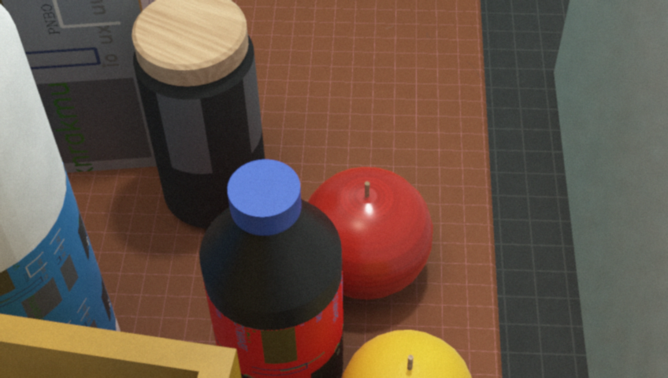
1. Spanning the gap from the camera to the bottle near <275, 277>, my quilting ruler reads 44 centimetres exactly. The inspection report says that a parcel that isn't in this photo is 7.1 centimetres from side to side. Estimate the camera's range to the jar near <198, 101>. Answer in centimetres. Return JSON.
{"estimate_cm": 51.2}
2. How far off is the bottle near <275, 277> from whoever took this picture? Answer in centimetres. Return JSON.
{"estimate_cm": 44}
